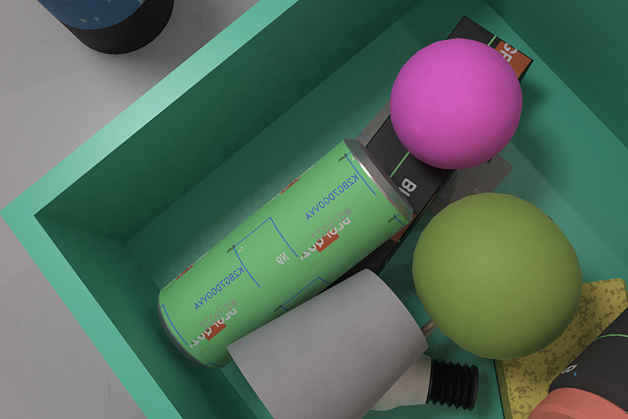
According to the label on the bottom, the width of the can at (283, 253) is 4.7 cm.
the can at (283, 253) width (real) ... 4.7 cm
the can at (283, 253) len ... 12.4 cm
